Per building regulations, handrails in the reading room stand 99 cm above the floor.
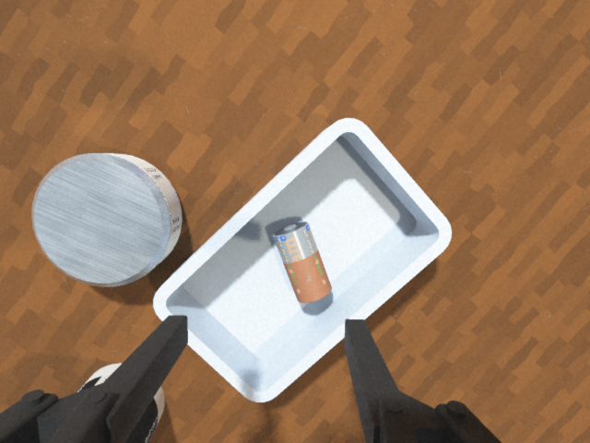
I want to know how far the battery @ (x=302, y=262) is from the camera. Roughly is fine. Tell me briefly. 24 cm from the camera.
